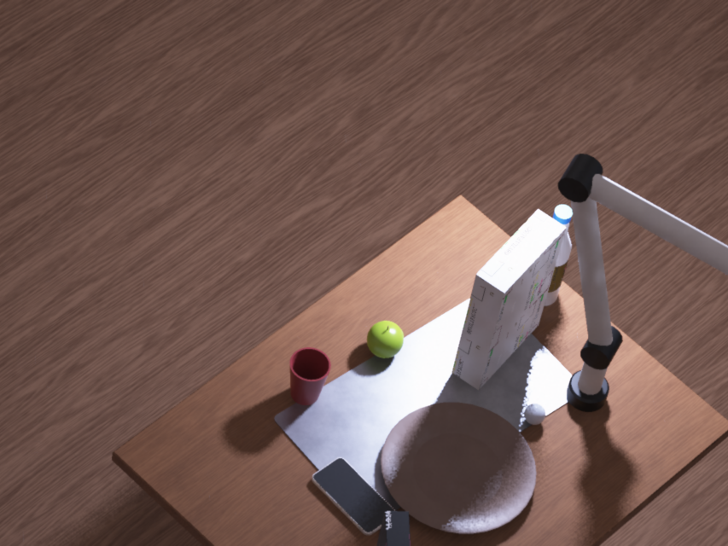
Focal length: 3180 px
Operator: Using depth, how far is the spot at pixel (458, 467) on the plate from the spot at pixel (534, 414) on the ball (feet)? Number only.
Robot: 0.5
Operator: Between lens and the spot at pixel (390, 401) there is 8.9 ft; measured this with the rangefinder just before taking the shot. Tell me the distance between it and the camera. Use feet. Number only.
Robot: 8.9
